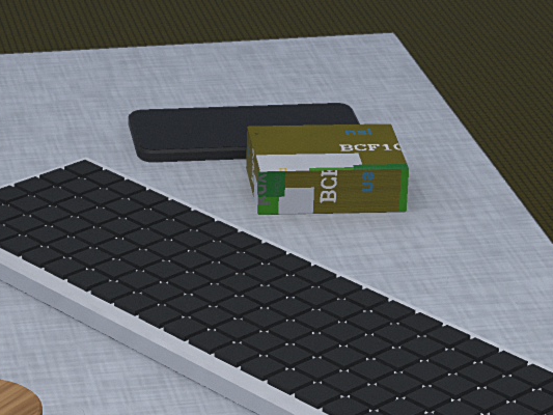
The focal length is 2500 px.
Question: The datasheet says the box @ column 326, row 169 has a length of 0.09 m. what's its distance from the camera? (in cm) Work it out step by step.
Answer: Actual span ≈ 9.0 cm (your figure)
Edges: (247, 170), (408, 167)
Span in pixels = √((408 - 247)² + (170 - 167)²) = 161 px
Depth = focal length · actual span / span in pixels = 2500 · 9.0 / 161 = 139.8 cm
